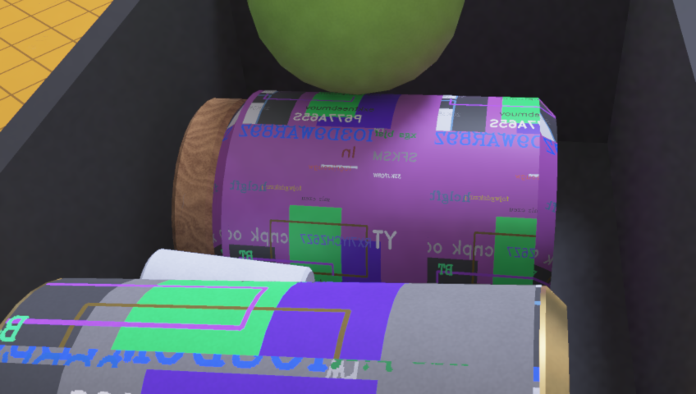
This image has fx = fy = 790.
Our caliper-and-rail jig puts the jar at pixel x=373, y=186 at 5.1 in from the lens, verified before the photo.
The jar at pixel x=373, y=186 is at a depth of 5.1 in.
